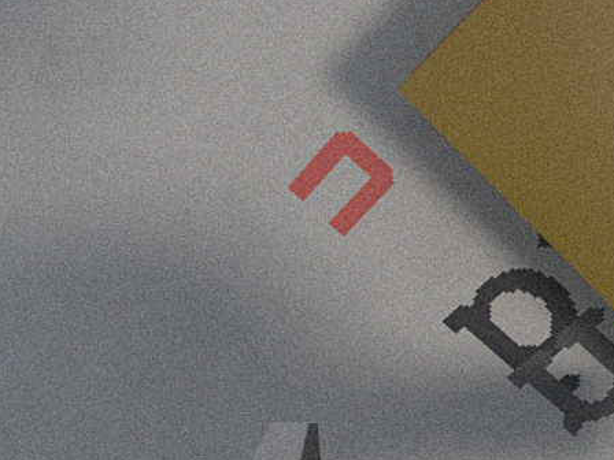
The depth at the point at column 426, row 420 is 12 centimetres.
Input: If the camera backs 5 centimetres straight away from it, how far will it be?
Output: That comes to 17 centimetres.
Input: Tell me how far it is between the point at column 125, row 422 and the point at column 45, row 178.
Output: It comes to 4.9 centimetres.
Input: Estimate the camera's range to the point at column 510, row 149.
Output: That's 8.2 centimetres.
